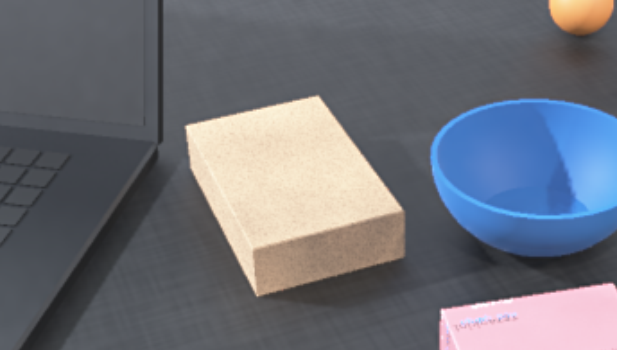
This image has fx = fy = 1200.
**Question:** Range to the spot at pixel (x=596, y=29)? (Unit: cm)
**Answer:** The distance between the lens and the spot at pixel (x=596, y=29) is 82.1 centimeters.

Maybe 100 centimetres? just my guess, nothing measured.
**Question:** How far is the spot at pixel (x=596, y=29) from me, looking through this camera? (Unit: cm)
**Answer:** Along the camera's viewing axis, the spot at pixel (x=596, y=29) is 82.1 centimeters out.

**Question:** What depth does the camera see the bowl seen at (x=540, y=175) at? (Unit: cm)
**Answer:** The range from the camera to the bowl seen at (x=540, y=175) is 67.7 centimeters.

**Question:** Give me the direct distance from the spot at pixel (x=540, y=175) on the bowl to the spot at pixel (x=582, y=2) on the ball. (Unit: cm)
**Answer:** The distance from the spot at pixel (x=540, y=175) on the bowl to the spot at pixel (x=582, y=2) on the ball is 17.9 centimeters.

